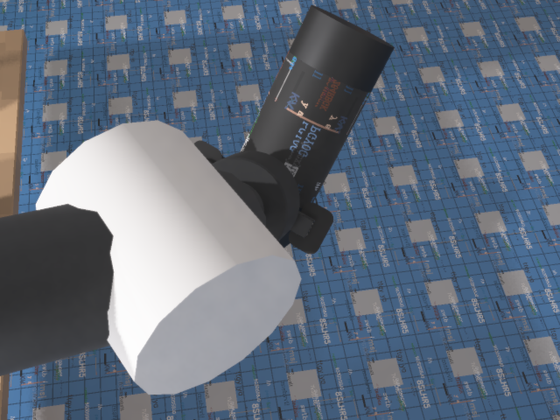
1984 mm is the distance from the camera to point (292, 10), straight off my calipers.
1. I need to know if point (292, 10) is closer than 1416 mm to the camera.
Nope
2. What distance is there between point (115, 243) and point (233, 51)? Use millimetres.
I get 1601 mm.
